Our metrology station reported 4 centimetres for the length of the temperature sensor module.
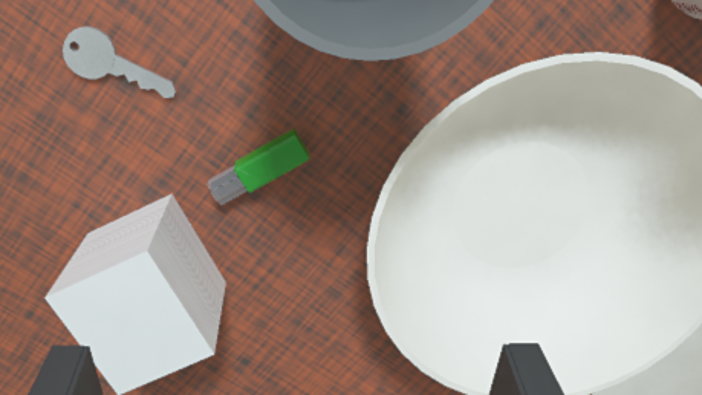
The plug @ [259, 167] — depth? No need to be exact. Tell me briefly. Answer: Roughly 27 centimetres from the viewpoint.
